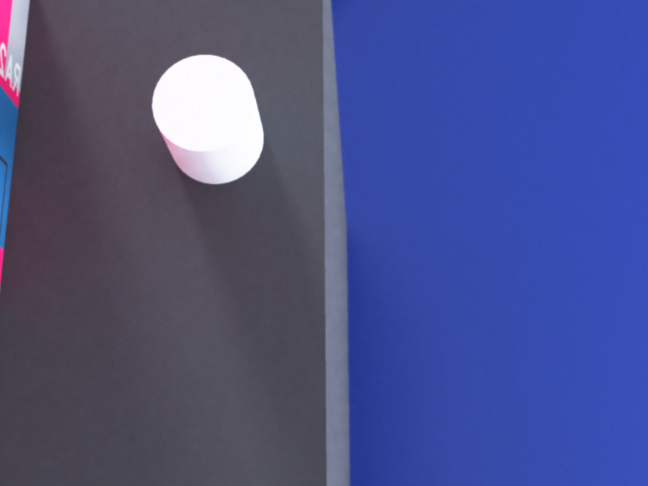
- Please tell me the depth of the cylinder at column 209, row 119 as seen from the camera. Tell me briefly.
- Depth: 29.8 centimeters.
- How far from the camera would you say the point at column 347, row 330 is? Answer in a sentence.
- It's about 70.6 centimeters away.
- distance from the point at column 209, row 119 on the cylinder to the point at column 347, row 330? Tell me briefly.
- Just about 41.7 centimeters.
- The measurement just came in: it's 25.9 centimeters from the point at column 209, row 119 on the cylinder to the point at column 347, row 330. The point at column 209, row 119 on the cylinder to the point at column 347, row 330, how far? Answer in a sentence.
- That's given as 25.9 centimeters.
